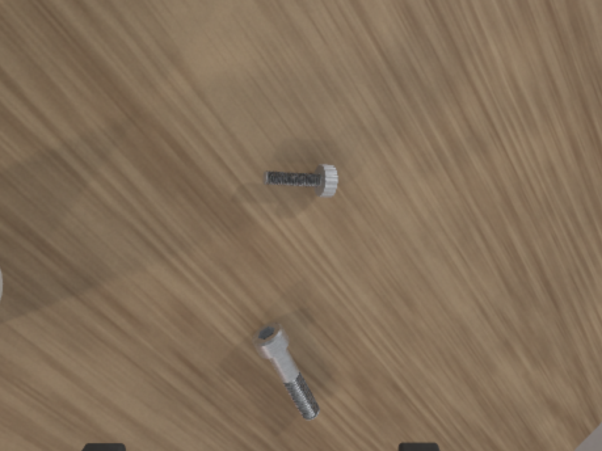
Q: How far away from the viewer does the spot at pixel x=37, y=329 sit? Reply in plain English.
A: The spot at pixel x=37, y=329 has a depth from the camera of 0.194 m.
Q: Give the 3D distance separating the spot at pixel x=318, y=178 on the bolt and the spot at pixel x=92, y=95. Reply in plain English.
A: In the real scene, the spot at pixel x=318, y=178 on the bolt and the spot at pixel x=92, y=95 are separated by 0.092 m, point to point.
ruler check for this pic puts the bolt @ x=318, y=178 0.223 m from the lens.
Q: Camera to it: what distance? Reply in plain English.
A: The z-distance from the camera to the bolt @ x=318, y=178 is 0.223 m.
